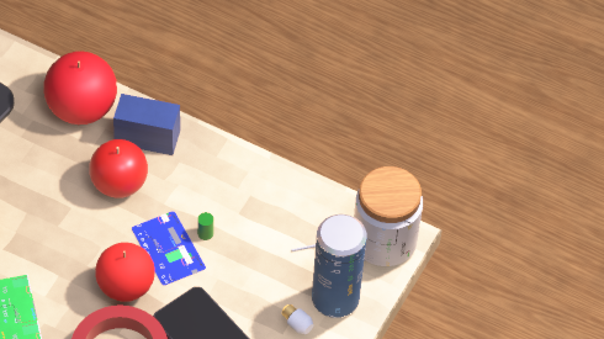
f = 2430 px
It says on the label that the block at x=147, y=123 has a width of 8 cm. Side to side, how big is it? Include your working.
Real size = 8.0 cm, as given
No estimate is needed, so the answer is 8.0 cm.
